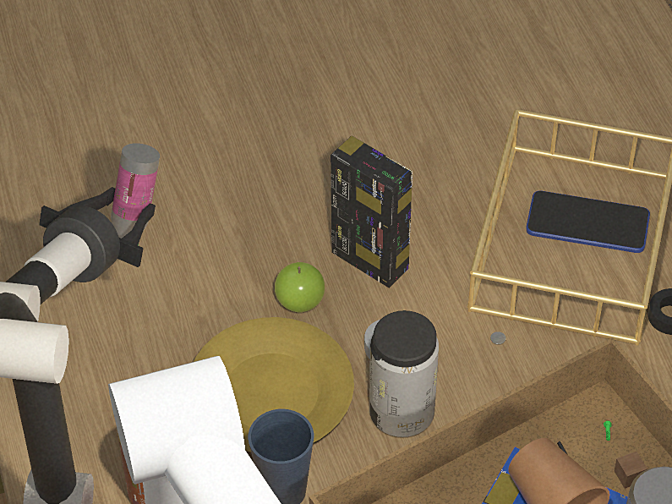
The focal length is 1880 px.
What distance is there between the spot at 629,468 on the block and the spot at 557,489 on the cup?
approx 0.15 metres
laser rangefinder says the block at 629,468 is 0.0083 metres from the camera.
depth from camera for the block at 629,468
0.0083 metres can't be right. It looks like about 2.06 metres.
